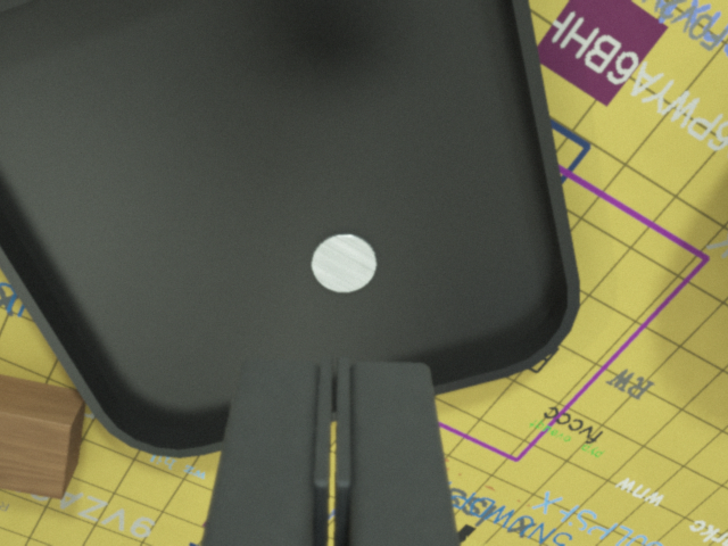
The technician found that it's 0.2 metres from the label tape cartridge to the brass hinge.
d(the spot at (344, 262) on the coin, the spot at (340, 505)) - 0.161 metres
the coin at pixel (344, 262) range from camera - 0.243 metres
